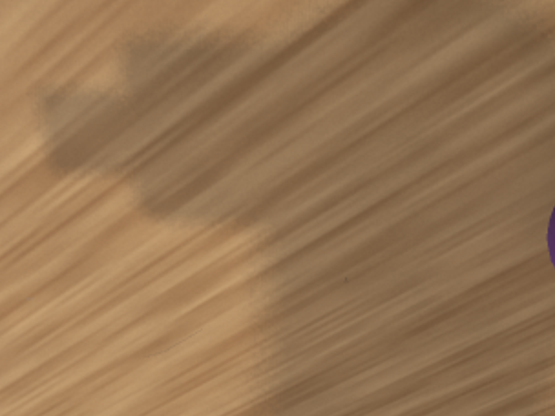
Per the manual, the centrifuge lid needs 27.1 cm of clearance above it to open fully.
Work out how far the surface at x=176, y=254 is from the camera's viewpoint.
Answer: About 19.9 cm
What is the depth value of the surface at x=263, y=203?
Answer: About 18.8 cm
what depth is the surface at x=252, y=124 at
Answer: About 17.3 cm
